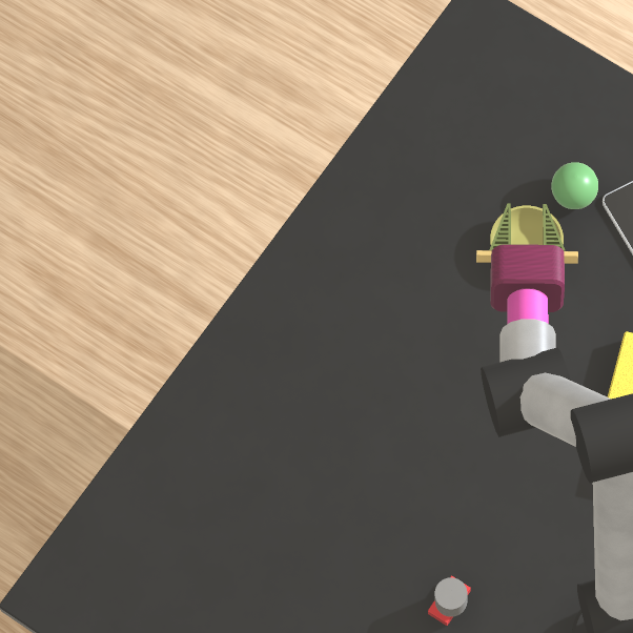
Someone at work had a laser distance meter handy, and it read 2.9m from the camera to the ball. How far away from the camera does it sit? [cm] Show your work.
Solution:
Depth = 290.0 cm, as given
Answer: 290.0 cm
